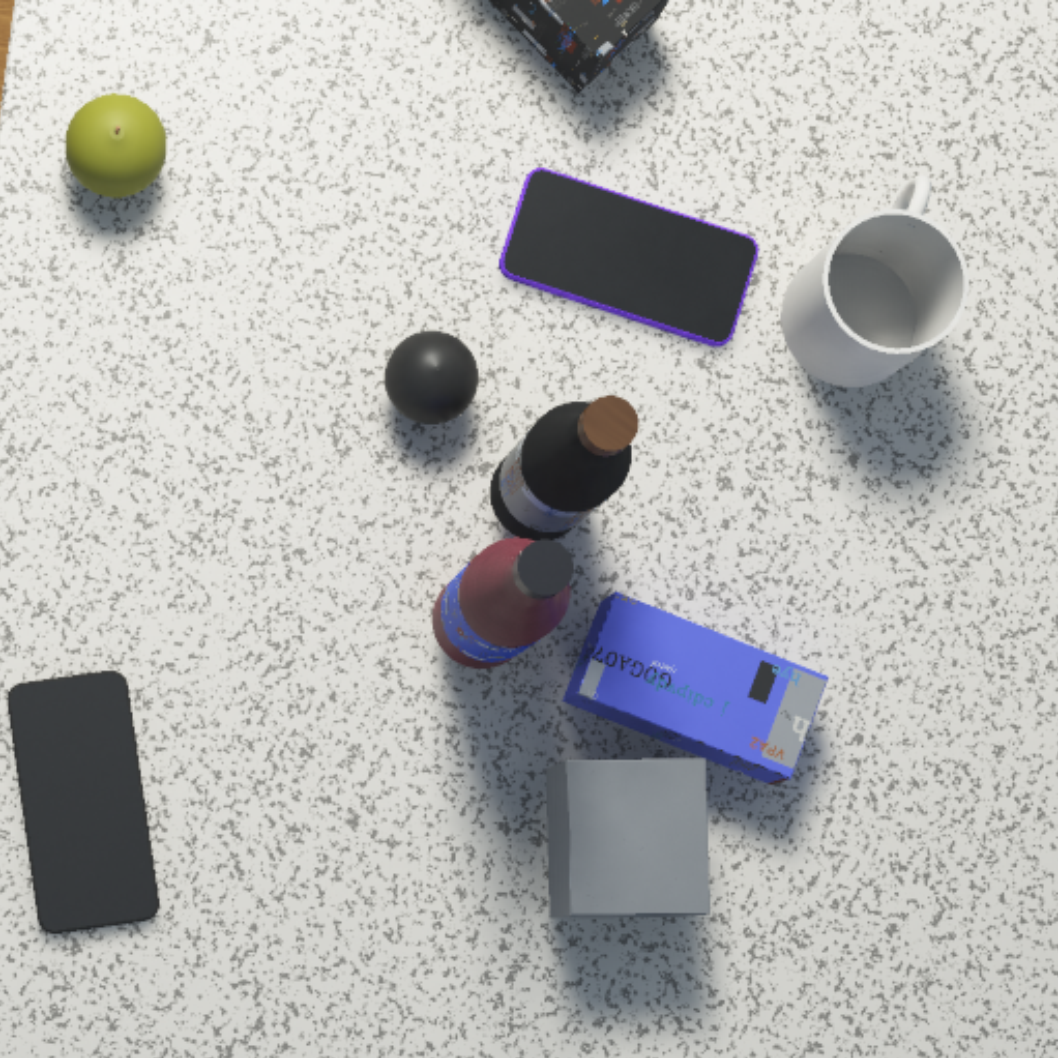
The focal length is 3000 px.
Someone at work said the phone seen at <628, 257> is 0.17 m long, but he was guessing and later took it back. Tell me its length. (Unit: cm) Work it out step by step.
Depth: about 184.3 cm
Edges: (514, 219), (744, 296)
Apparent size = sqrt((744 - 514)^2 + (296 - 219)^2) = 243 px
Physical size = depth * apparent size / focal length = 184.3 * 243 / 3000 = 14.9 cm
